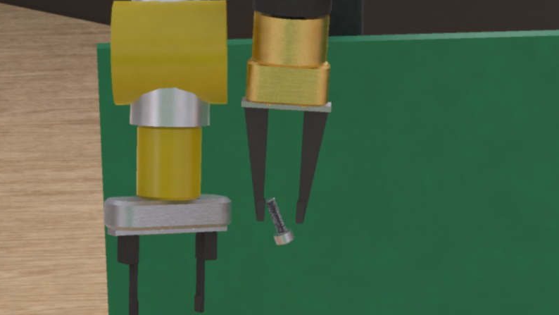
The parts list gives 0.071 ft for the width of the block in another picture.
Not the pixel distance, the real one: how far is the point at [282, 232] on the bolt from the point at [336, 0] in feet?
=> 1.4 ft
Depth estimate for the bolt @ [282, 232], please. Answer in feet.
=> 5.8 ft
